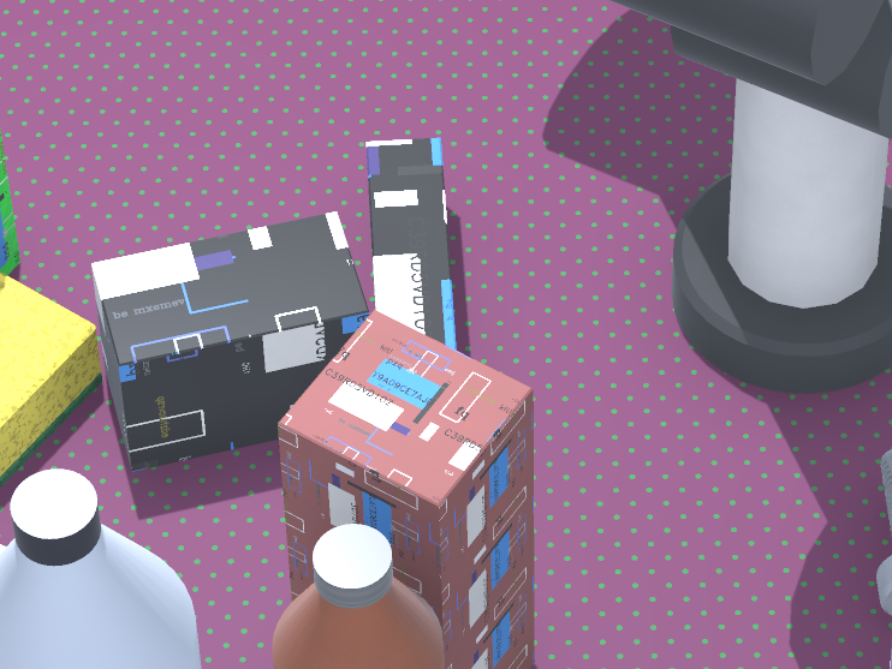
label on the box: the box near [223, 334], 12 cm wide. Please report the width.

12 cm

